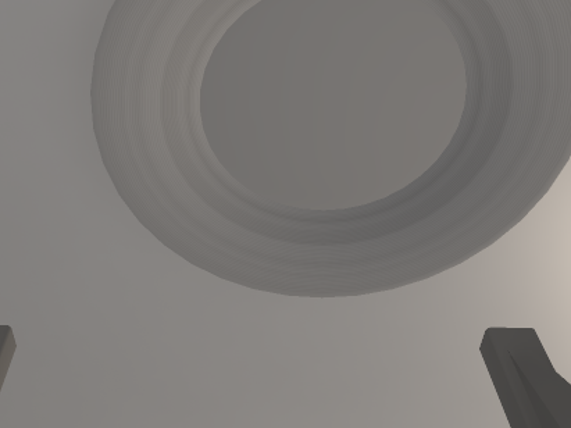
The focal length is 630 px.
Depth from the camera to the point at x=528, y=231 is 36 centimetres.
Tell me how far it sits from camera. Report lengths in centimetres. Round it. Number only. 36
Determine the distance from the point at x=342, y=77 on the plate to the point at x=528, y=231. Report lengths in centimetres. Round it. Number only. 15
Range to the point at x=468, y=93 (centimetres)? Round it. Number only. 30
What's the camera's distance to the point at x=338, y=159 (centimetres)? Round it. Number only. 32
